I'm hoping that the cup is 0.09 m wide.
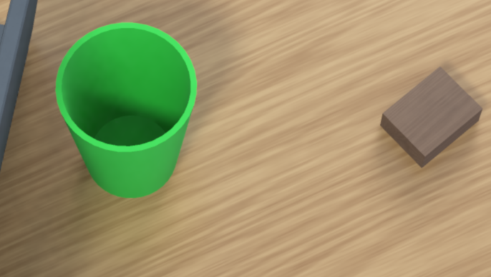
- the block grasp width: 0.05 m
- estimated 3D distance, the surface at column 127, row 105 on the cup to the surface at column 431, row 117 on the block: 0.16 m
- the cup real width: 0.07 m
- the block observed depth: 1.09 m
